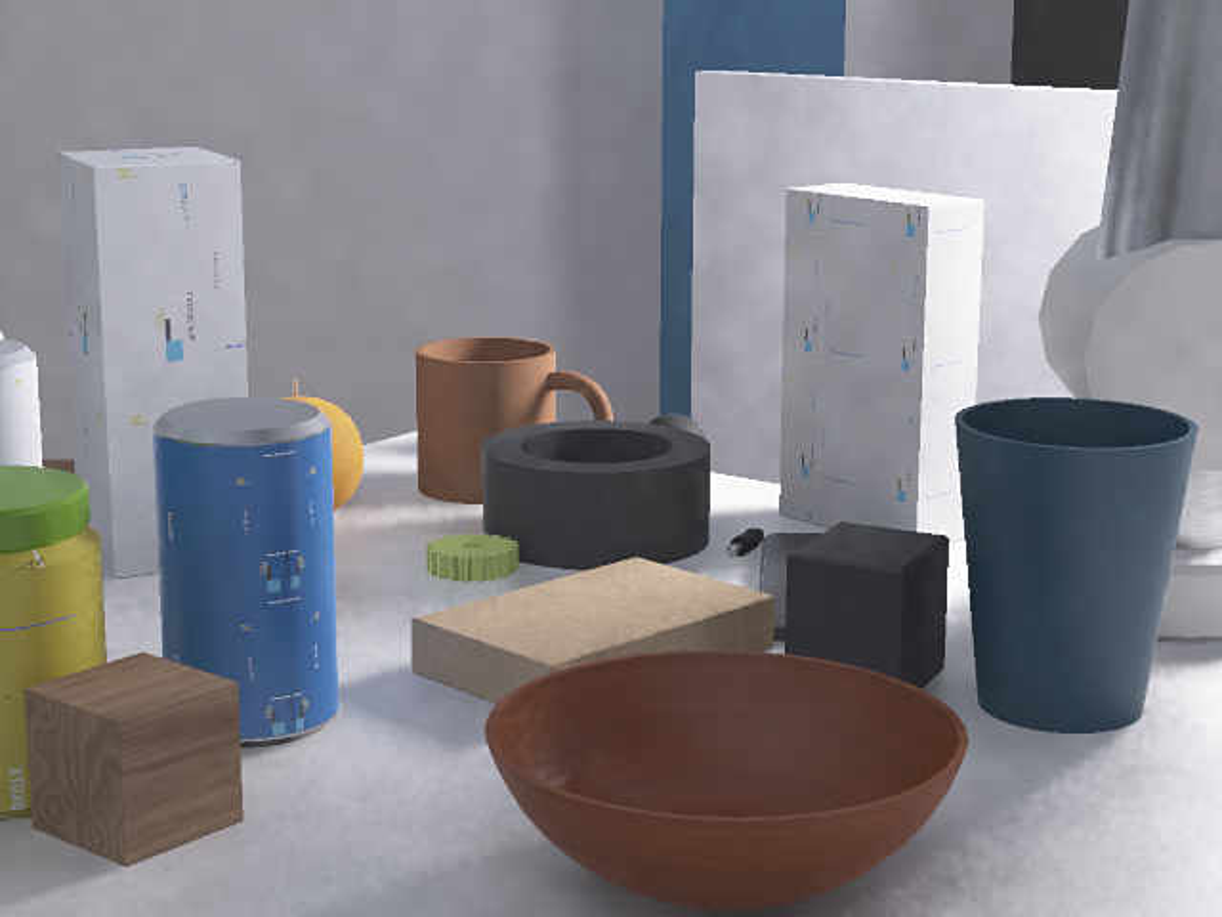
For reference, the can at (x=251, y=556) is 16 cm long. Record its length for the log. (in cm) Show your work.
Actual span ≈ 16.0 cm (as stated)
No estimate is needed, so the answer is 16.0 cm.
